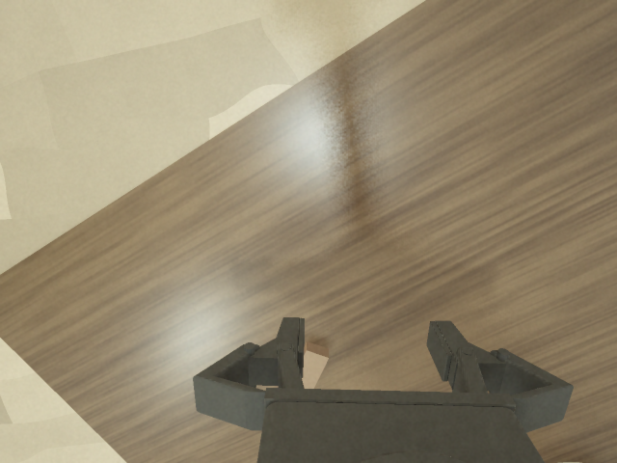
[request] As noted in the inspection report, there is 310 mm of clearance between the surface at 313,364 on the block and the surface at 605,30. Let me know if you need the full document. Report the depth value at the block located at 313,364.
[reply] That's 318 mm.
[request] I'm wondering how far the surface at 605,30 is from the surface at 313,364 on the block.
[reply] The answer is 310 mm.
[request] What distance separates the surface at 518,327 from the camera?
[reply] 314 mm from the camera.
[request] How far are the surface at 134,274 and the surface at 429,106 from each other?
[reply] Straight line: 258 mm.
